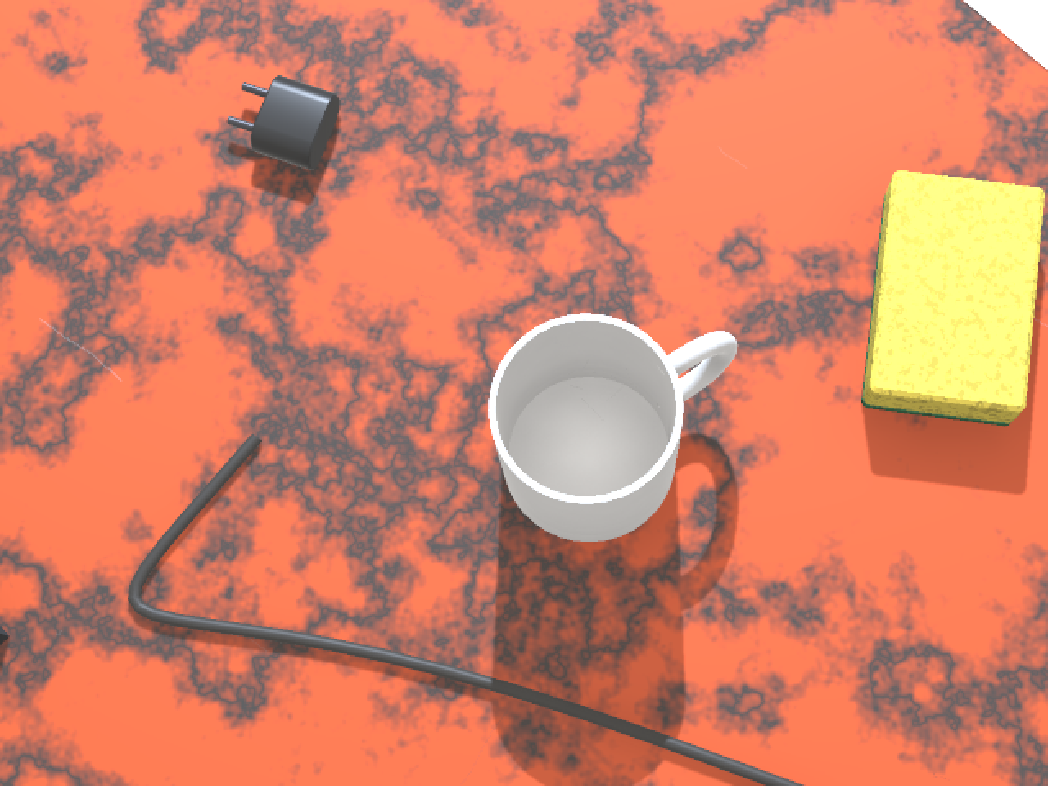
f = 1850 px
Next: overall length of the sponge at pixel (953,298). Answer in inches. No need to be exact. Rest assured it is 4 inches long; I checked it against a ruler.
4
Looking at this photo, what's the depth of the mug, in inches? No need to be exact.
31
